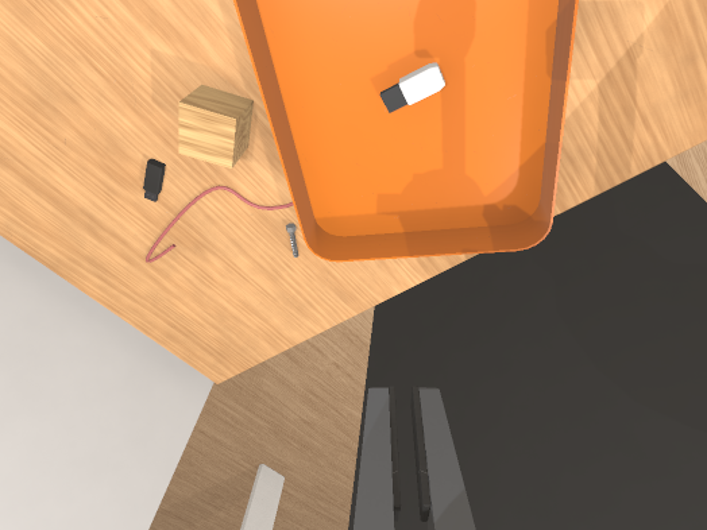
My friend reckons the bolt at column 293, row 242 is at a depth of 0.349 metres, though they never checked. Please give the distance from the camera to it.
about 0.466 metres

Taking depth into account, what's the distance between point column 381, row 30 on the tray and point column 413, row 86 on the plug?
about 0.049 metres

